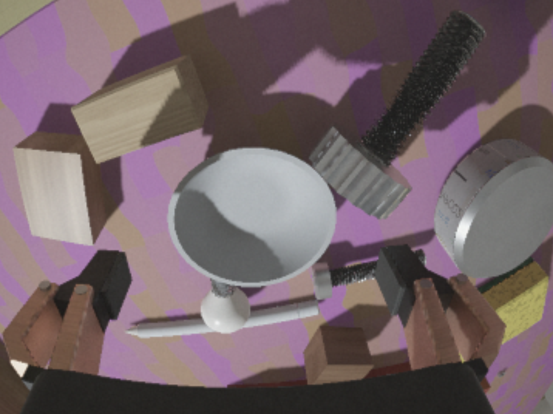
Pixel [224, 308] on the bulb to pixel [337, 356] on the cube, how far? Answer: ~9.1 centimetres
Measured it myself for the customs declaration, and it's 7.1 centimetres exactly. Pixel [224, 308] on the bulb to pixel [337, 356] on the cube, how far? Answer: No need to estimate: it's 7.1 centimetres.
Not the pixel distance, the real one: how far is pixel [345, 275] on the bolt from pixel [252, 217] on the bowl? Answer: I get 5.1 centimetres.
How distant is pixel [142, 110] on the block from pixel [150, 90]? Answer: 0.7 centimetres
